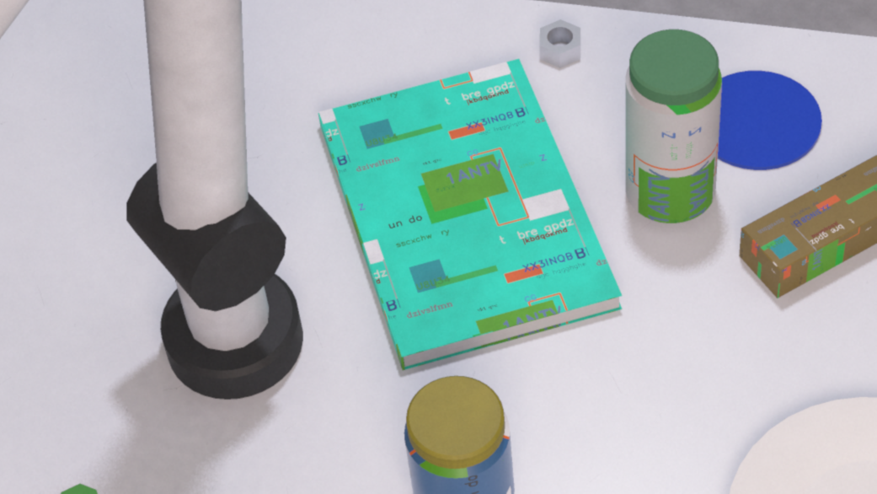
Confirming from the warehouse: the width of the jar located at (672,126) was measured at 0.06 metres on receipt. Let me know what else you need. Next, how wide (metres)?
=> 0.06 metres.
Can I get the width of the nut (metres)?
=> 0.03 metres.
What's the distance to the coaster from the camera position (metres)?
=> 1.43 metres.
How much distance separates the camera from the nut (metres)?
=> 1.5 metres.
